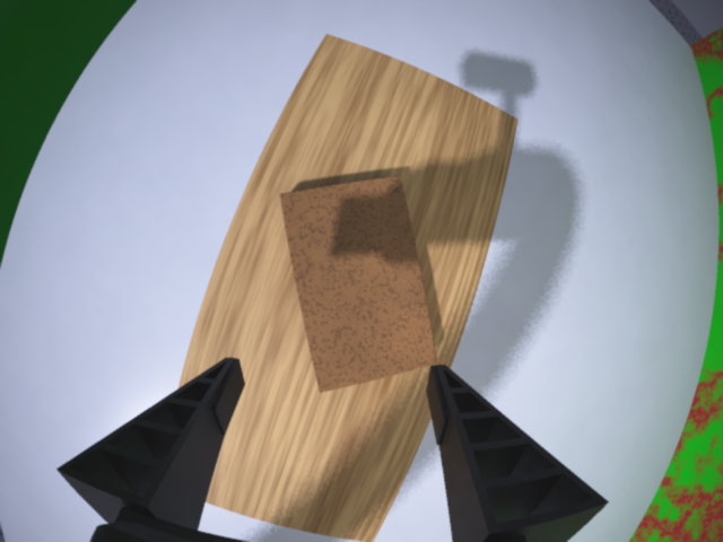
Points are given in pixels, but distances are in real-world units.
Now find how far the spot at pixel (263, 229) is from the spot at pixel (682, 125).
~0.686 metres
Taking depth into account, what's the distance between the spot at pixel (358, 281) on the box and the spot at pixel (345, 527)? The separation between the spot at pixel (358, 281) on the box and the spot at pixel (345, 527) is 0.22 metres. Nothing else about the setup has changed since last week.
0.22 metres
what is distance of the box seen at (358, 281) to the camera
~0.225 metres
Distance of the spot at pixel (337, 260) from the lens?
~0.223 metres
